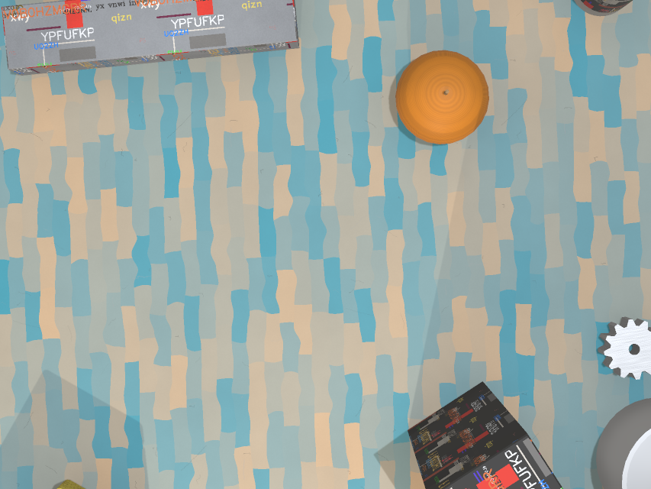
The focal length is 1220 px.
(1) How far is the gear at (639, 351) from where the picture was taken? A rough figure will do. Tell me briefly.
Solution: Roughly 83 centimetres.
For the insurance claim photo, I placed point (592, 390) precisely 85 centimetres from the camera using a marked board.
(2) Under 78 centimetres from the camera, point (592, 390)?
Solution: no
